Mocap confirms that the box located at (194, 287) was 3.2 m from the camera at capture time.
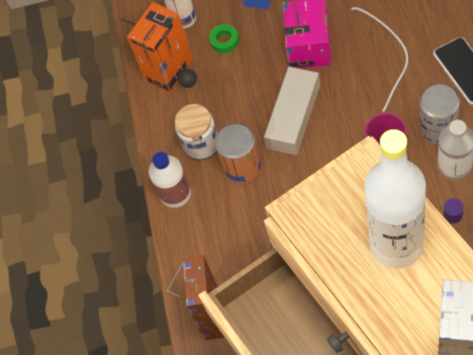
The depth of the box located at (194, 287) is 3.2 m.
